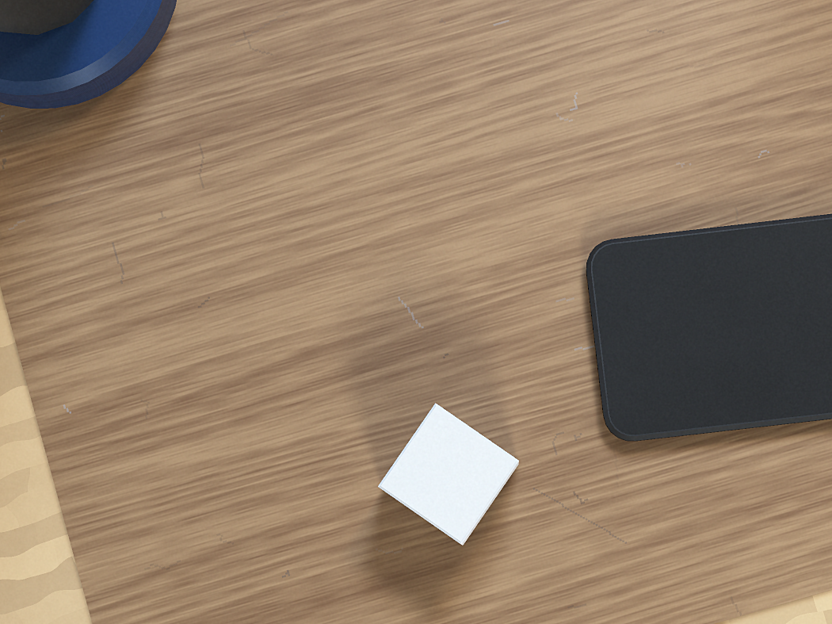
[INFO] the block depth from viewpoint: 887 mm
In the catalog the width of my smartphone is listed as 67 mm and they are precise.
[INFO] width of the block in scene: 34 mm
